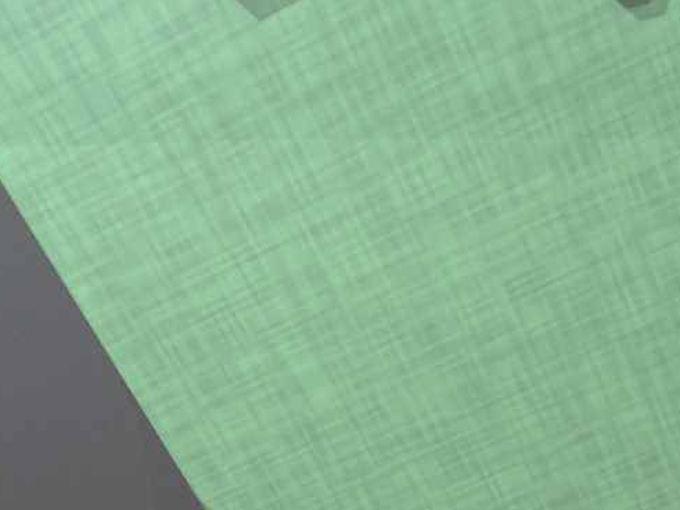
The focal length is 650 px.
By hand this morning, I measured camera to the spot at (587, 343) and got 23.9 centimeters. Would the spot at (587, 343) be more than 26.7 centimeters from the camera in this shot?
Nope.

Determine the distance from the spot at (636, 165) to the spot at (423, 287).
~8.5 centimeters.

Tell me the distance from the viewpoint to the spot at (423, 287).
~23.5 centimeters.

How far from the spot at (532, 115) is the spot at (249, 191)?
~10 centimeters.

